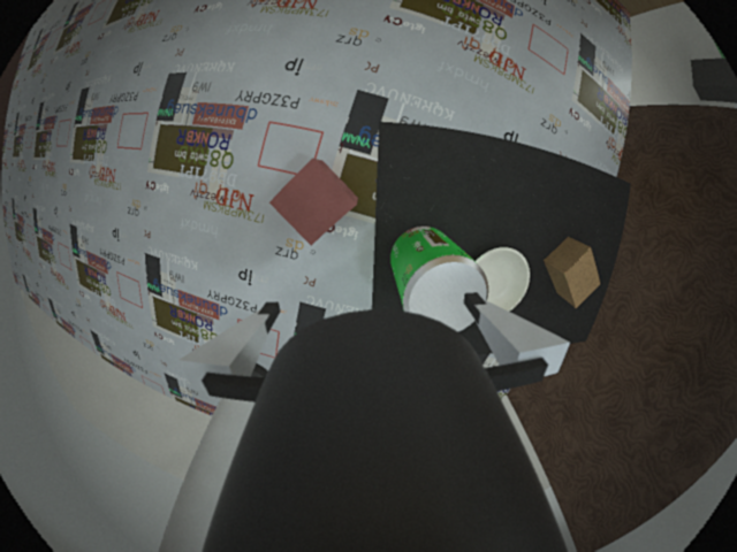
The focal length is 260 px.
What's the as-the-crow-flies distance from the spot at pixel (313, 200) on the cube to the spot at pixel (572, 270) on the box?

Approx. 12.4 inches.

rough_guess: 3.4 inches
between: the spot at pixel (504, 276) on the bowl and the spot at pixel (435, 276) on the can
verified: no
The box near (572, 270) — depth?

Approx. 10.2 inches.

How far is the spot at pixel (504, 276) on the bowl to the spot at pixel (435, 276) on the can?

Approx. 6.9 inches.

